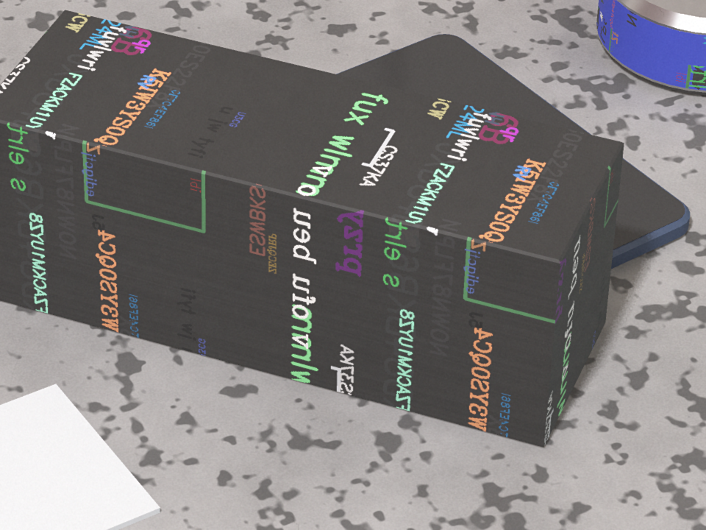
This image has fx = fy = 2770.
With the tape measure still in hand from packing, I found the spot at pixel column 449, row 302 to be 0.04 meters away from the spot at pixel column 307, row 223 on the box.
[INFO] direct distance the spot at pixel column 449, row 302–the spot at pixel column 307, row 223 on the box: 0.04 meters
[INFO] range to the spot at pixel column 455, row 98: 0.8 meters
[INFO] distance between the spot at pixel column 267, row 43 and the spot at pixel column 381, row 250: 0.17 meters
